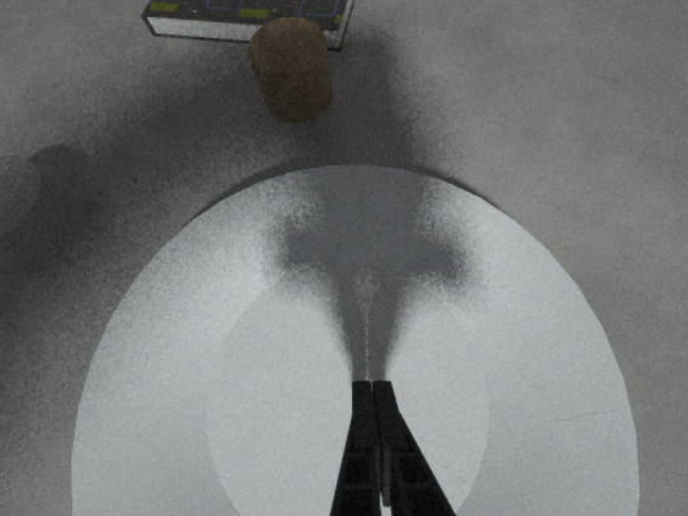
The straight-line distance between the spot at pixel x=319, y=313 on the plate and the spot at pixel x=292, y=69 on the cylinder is 12.4 cm.
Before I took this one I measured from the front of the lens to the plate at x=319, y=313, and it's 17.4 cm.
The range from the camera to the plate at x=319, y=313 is 17.4 cm.
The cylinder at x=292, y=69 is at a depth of 18.9 cm.
